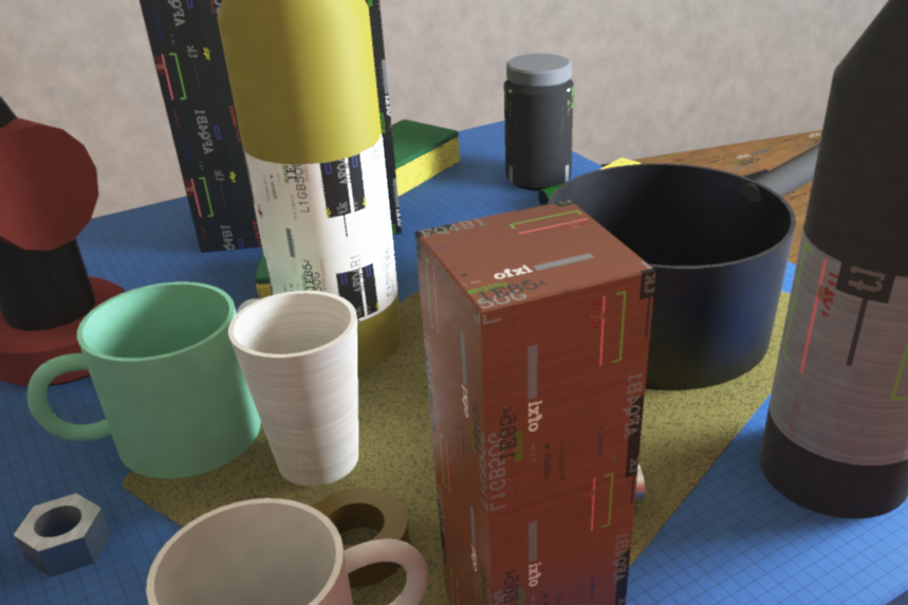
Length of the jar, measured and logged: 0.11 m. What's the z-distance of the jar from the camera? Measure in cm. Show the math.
Real size ≈ 11.0 cm (from the question)
Endpoints: (539, 54), (539, 189)
Size in pixels = 189 - 54 = 135 px
Focal length ≈ 880 px
Distance = focal length × real size / size in pixels = 880 × 11.0 / 135 = 71.7 cm
